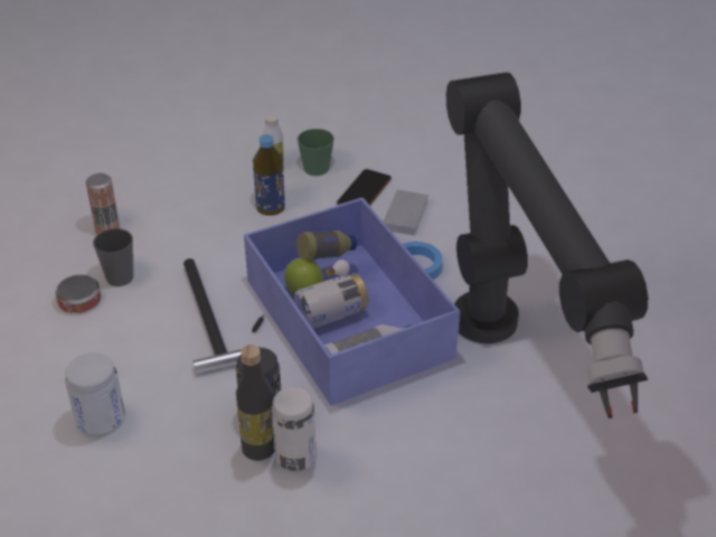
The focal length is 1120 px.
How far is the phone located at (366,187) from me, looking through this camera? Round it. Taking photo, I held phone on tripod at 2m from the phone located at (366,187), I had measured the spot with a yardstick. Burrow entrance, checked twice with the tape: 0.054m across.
2m
